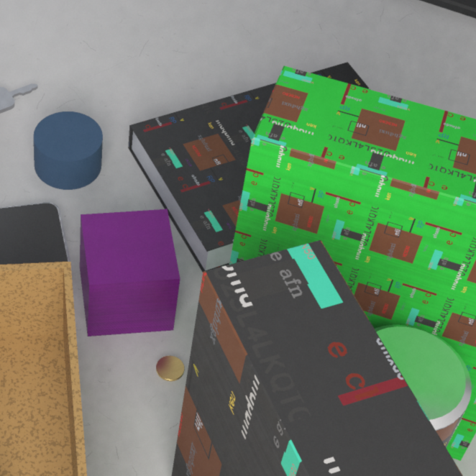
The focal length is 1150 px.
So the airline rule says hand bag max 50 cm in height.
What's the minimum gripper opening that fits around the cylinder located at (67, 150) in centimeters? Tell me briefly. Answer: Probably around 4.9 cm.
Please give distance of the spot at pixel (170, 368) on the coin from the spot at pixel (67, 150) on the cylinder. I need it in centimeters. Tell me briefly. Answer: I get 18.1 cm.
